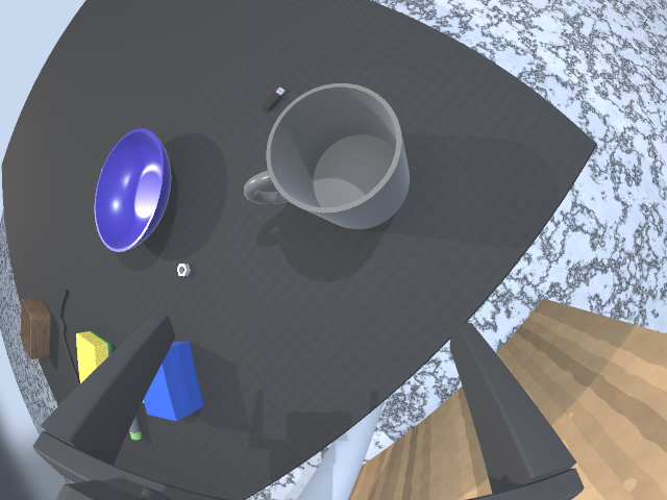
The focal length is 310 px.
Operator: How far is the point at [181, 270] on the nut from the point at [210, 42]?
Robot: approx. 301 mm
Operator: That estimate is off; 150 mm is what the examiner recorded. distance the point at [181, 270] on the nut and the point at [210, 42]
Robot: 150 mm
